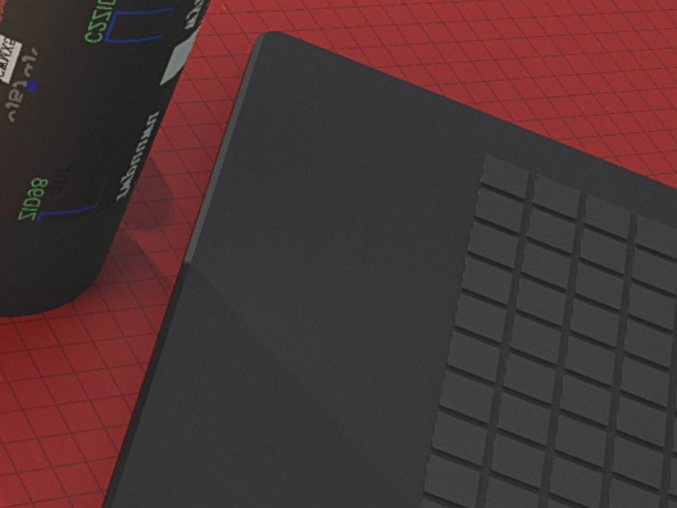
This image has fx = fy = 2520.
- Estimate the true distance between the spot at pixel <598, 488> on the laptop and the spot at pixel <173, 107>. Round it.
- It comes to 0.2 metres.
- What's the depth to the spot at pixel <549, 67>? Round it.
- About 0.94 metres from the camera.
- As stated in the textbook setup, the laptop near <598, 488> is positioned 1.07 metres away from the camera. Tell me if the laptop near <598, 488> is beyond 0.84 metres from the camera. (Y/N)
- Y
